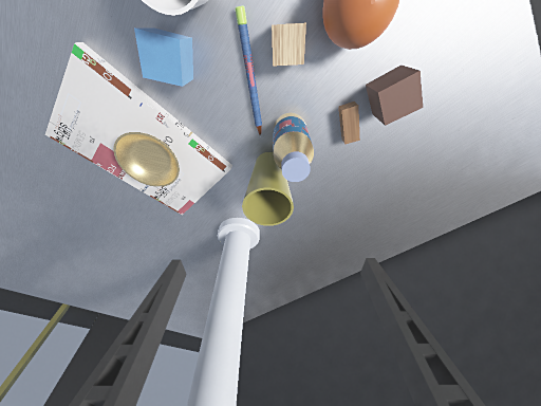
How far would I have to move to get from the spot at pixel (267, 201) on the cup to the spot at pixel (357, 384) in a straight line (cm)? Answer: 45.6
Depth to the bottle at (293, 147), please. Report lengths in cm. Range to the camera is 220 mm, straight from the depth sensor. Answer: 22
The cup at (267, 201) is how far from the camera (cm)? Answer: 30.7
